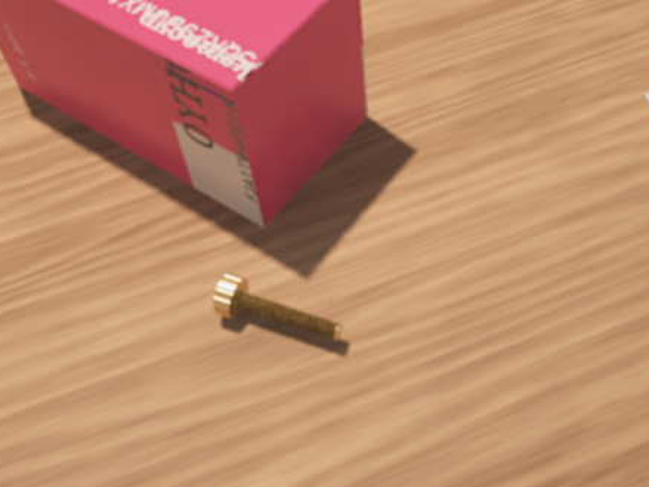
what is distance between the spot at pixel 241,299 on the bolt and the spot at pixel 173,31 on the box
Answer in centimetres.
8.9 centimetres
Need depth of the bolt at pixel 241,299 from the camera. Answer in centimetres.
30.9 centimetres
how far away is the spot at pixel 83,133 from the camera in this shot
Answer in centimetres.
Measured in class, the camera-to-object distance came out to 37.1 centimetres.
37.1 centimetres
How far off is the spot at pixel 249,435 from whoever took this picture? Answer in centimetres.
29.2 centimetres
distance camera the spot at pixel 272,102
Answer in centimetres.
30.1 centimetres
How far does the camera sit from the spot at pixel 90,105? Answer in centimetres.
35.5 centimetres
